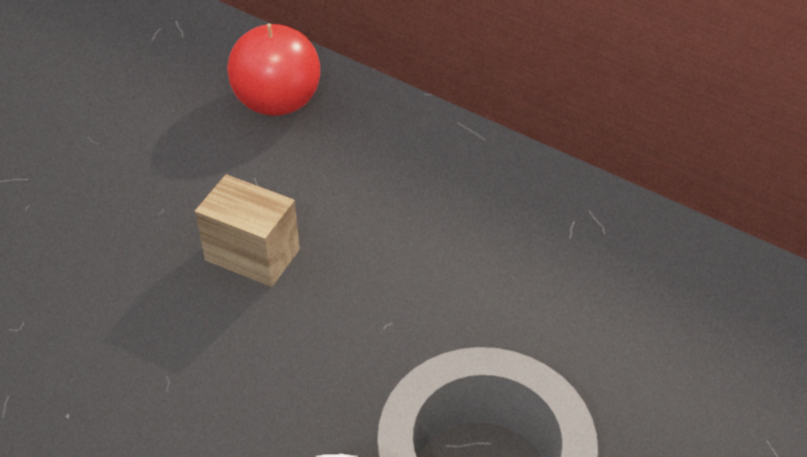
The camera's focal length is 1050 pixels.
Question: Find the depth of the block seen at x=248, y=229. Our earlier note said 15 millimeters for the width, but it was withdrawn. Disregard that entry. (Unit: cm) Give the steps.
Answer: Physical size ≈ 7.0 cm
Opposite edges: (197, 209), (297, 249)
Apparent size = sqrt((297 - 197)^2 + (249 - 209)^2) = 108 px
Distance from the camera = focal length * physical size / apparent size = 1050 * 7.0 / 108 = 68.1 cm
